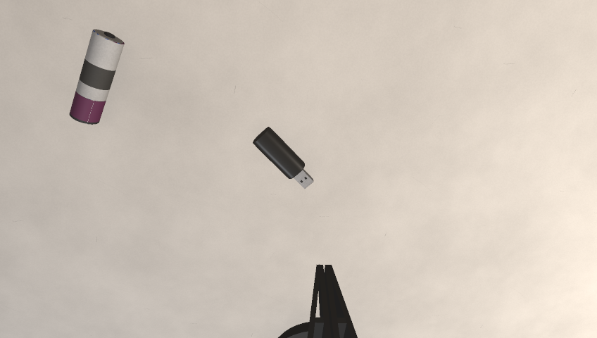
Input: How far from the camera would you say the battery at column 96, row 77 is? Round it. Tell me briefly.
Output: 15 centimetres.
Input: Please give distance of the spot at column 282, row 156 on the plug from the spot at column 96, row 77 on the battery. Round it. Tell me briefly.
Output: About 11 centimetres, straight-line.
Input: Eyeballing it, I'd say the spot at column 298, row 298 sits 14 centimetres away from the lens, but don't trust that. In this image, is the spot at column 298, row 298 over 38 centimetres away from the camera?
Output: no
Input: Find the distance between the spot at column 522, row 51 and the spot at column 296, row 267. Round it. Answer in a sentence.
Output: It comes to 21 centimetres.
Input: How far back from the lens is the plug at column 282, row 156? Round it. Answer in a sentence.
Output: It's roughly 18 centimetres from the lens.
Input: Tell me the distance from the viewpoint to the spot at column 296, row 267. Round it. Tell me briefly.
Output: Close to 23 centimetres.
